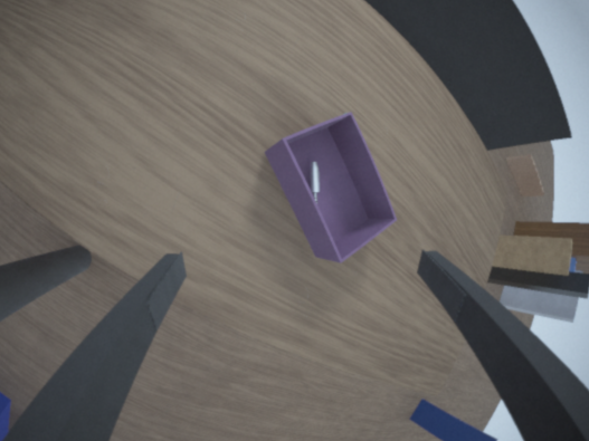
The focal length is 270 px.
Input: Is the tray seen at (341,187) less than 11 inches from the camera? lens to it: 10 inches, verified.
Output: yes
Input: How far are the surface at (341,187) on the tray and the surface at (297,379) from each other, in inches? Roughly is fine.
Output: approx. 35 inches
